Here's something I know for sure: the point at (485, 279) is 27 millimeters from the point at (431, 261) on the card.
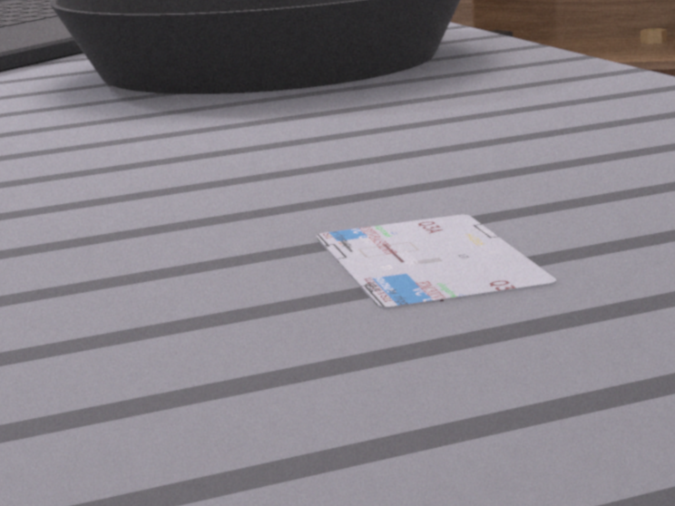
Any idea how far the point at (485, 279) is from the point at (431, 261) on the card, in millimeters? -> I get 27 millimeters.
